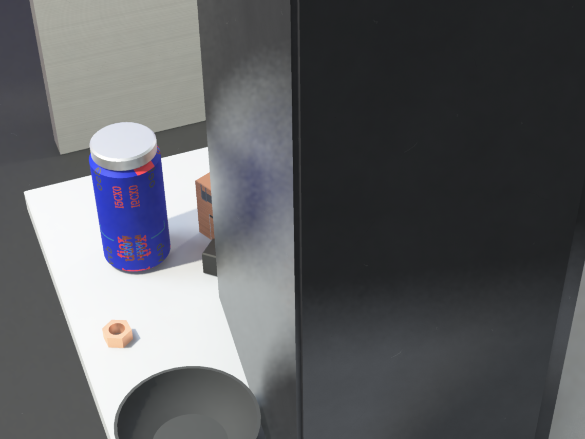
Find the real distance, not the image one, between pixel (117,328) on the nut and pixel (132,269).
About 85 mm.
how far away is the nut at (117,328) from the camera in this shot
Somewhere near 1122 mm.
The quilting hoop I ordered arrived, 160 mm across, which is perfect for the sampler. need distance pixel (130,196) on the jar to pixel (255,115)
They're about 367 mm apart.
